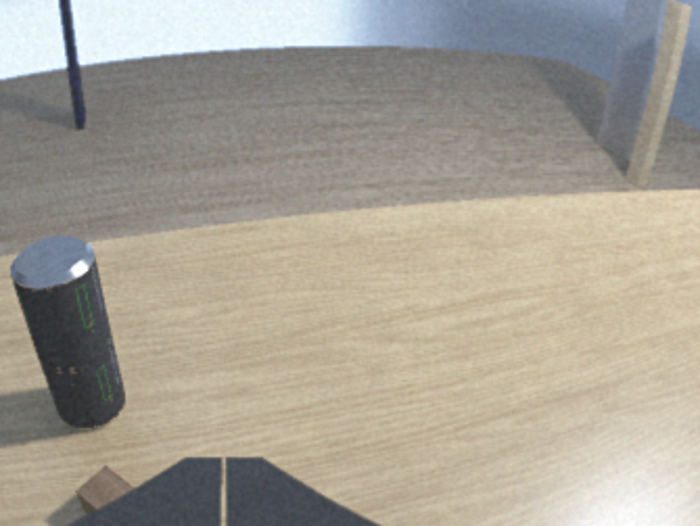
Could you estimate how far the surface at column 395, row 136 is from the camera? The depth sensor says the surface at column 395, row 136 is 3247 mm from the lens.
3247 mm.
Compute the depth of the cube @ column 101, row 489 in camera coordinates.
Roughly 334 mm.
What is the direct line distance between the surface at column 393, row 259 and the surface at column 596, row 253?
Roughly 329 mm.
